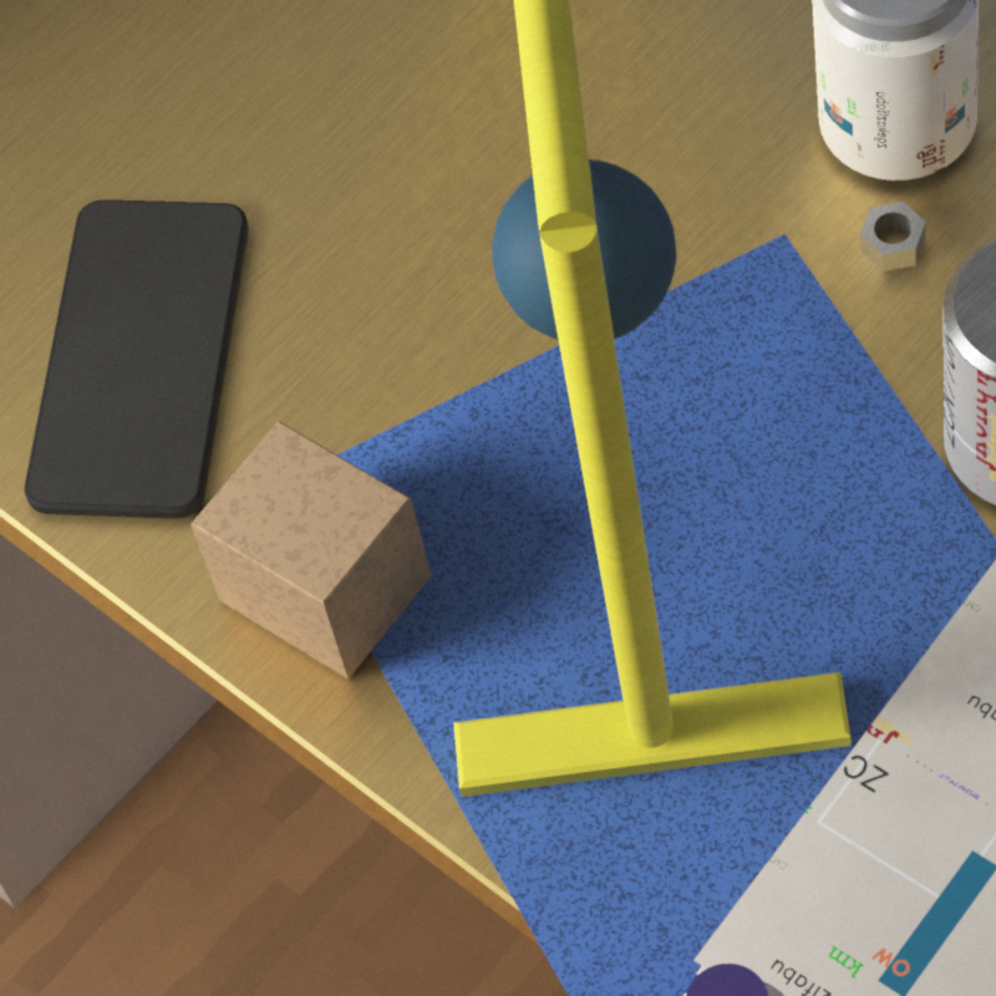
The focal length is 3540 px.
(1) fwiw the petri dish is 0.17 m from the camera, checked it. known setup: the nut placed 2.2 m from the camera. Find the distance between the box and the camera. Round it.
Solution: 2 m.
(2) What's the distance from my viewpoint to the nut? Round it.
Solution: 2.2 m.
